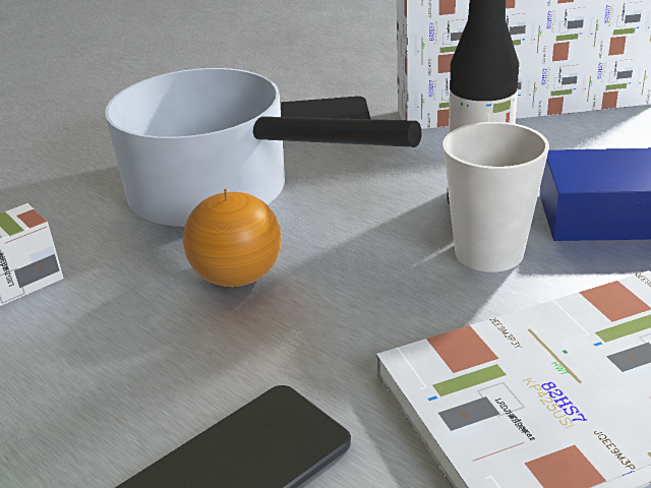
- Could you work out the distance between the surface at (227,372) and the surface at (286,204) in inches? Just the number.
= 10
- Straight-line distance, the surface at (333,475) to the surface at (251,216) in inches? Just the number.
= 9
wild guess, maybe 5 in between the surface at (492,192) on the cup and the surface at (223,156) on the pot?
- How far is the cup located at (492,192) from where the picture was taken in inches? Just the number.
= 26
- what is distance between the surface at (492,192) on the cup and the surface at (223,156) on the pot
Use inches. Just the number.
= 10
